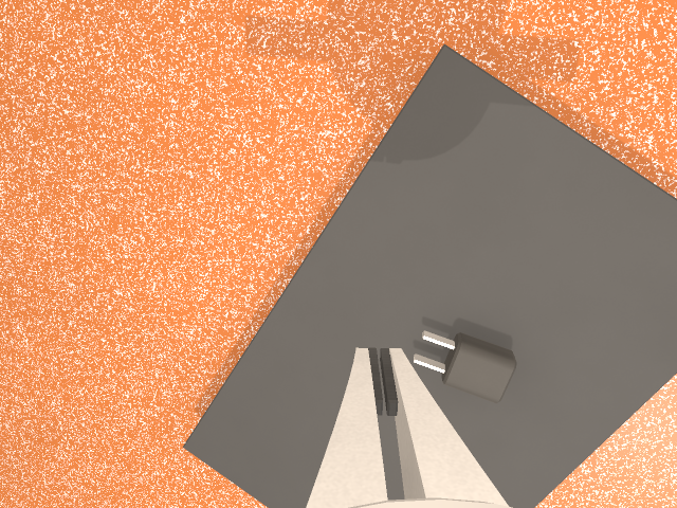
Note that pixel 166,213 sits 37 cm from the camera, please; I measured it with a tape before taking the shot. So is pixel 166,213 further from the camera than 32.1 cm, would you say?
Yes
